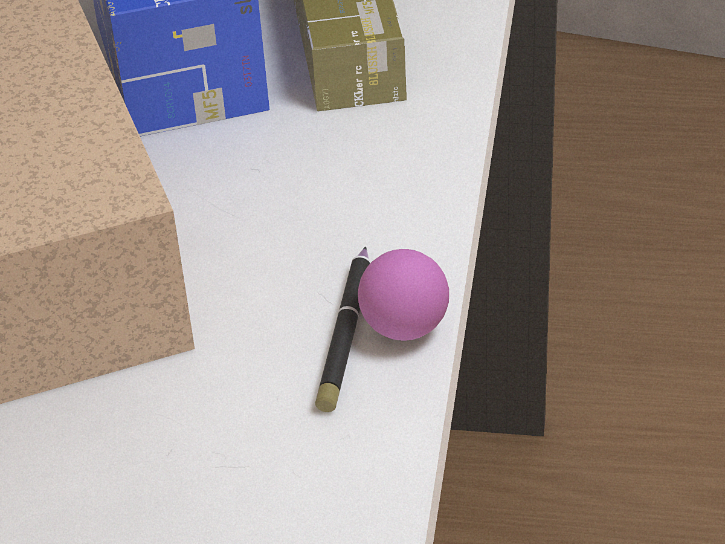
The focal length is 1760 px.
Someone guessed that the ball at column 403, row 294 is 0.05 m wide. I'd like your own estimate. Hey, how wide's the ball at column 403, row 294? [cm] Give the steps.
Distance from the camera ≈ 75.7 cm
Endpoints: (357, 294), (449, 294)
Apparent size = 449 − 357 = 92 px
Actual size = distance from the camera × apparent size / focal length = 75.7 × 92 / 1760 = 4.0 cm
